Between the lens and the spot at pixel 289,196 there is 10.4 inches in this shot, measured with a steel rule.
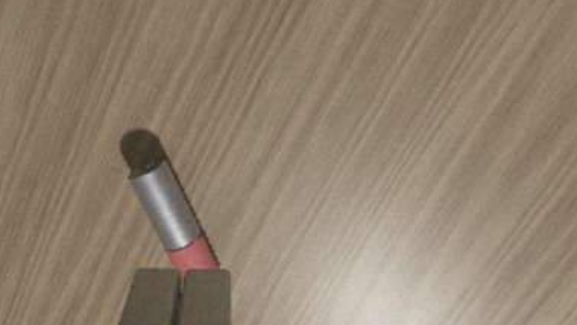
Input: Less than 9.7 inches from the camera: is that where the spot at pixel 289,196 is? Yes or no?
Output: no
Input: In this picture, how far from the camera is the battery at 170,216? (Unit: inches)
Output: approximately 9.4 inches
